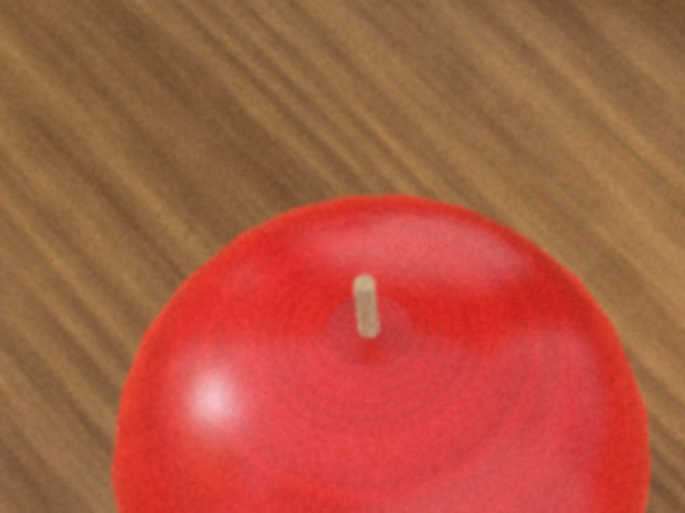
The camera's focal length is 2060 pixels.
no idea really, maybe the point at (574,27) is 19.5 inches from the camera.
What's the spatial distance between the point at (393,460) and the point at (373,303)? 0.7 inches
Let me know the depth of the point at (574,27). 14.4 inches
